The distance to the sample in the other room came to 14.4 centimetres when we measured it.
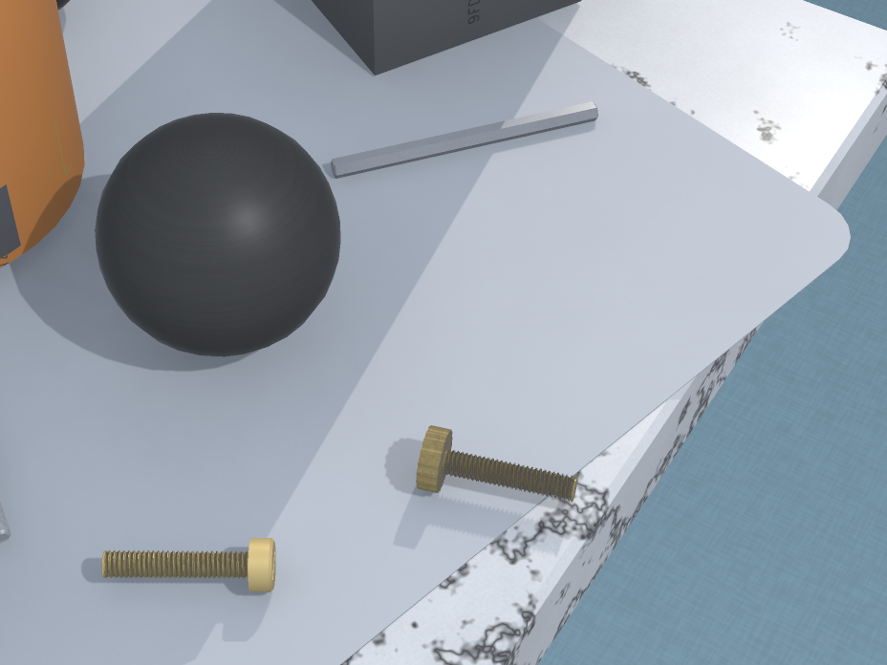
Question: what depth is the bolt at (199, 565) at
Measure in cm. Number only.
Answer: 36.9

